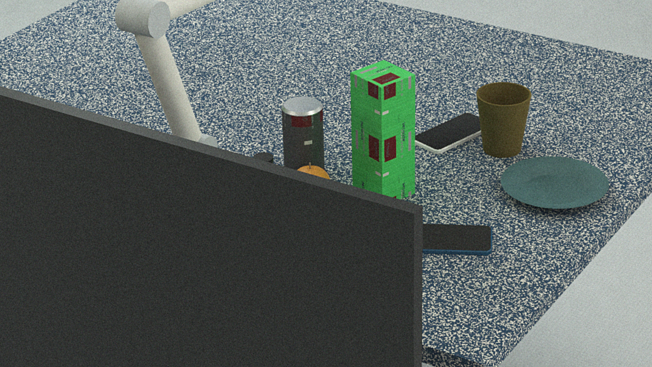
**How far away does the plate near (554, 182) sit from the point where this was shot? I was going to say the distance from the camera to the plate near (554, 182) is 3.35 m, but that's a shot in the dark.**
Somewhere near 2.47 m.

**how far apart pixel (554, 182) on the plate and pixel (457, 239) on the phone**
roughly 0.24 m

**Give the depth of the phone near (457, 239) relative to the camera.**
Approximately 2.31 m.

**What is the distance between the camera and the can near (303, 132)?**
I'd estimate 2.46 m.

